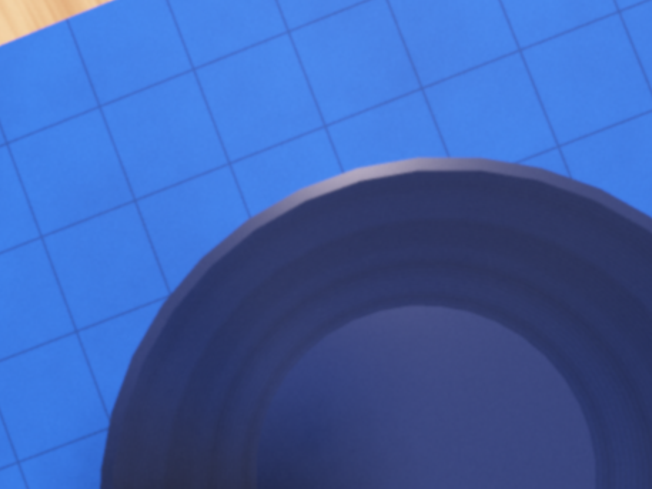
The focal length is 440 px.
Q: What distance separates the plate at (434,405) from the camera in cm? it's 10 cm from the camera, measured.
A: 10 cm
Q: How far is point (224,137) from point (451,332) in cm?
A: 6.9 cm
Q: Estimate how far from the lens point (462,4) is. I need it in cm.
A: 11.3 cm
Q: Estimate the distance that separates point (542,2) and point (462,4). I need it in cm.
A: 1.8 cm
